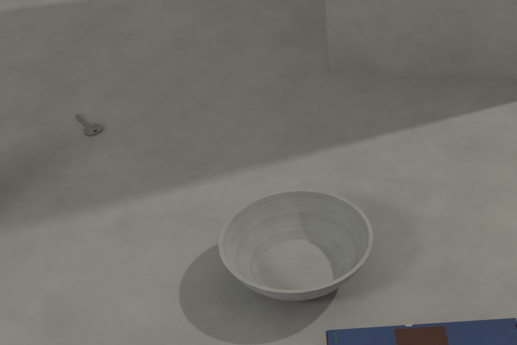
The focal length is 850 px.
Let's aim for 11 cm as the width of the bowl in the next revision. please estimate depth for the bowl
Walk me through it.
Actual span ≈ 11.5 cm
Endpoints: (221, 258), (372, 231)
Span in pixels = √((372 − 221)² + (258 − 231)²) = 153 px
Depth = focal length × actual span / span in pixels = 850 × 11.5 / 153 = 63.9 cm
